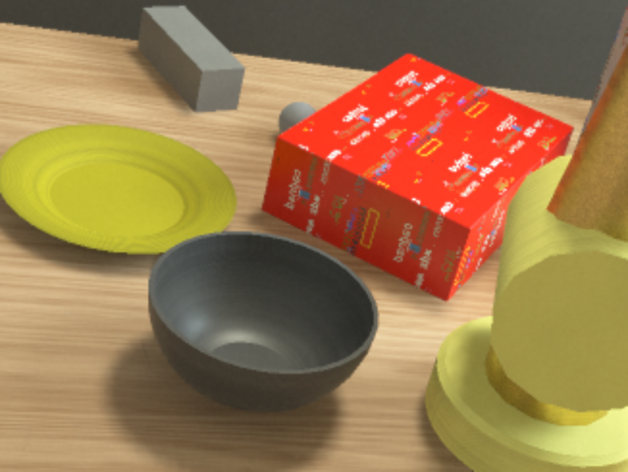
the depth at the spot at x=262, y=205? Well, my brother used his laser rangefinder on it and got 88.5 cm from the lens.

88.5 cm.

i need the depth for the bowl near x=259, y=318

76.7 cm.

